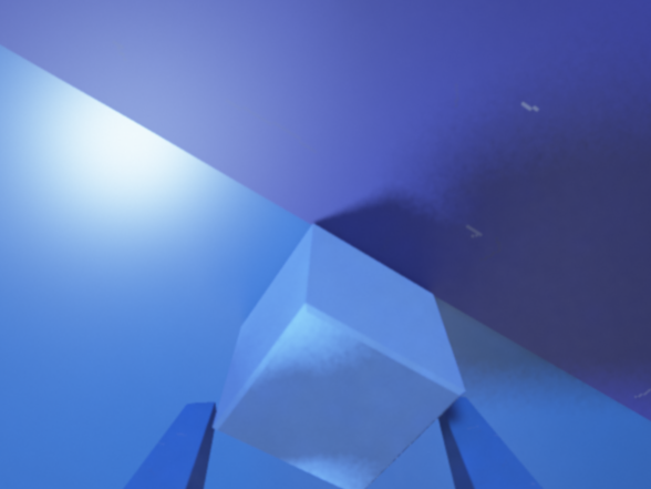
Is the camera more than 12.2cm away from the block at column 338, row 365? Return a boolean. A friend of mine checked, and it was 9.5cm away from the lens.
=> False
